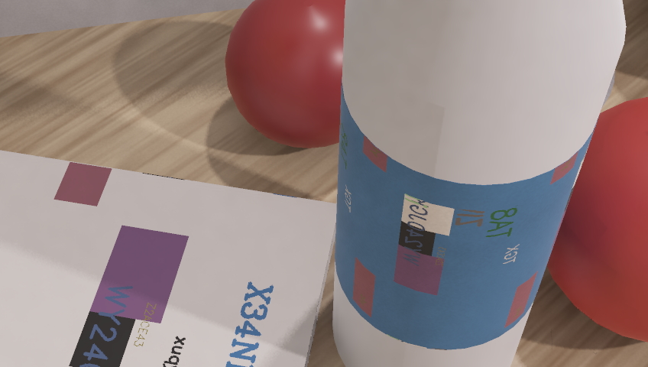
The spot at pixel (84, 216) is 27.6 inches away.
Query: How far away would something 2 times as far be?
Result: 55.2 inches.
